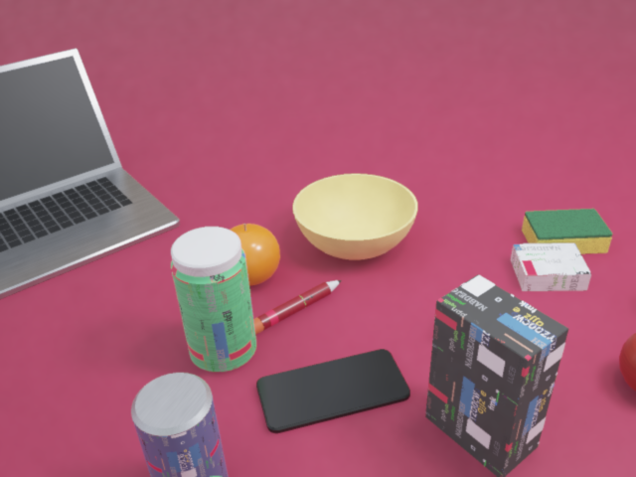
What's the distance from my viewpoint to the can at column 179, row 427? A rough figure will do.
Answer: roughly 49 cm
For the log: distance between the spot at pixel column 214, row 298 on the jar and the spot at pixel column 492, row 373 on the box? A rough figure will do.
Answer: roughly 28 cm
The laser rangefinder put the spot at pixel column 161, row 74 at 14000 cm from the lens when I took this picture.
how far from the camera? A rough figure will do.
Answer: It looks closer to 149 cm, so I'd double-check that 14000 cm.
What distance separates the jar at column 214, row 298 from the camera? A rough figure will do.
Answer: roughly 64 cm
